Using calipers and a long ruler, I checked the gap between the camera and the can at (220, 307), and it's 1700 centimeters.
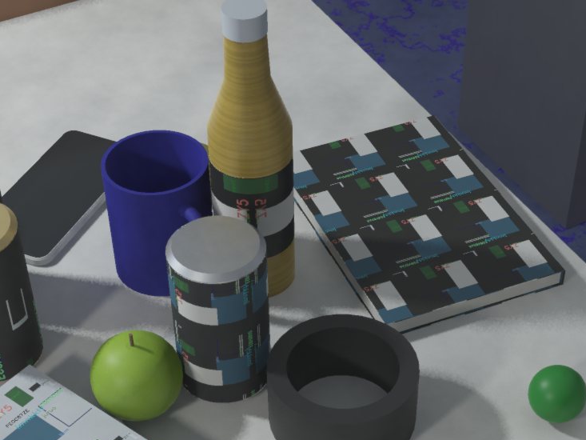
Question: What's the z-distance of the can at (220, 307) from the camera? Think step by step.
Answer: 1700 centimeters can't be right, so I'll go by the picture.
Actual span ≈ 13.2 cm
Opposite edges: (214, 216), (222, 403)
Span in pixels = √((222 − 214)² + (403 − 216)²) = 187 px
Focal length ≈ 1310 px
Distance from the camera = focal length × actual span ÷ span in pixels = 1310 × 13.2 ÷ 187 = 92.5 cm
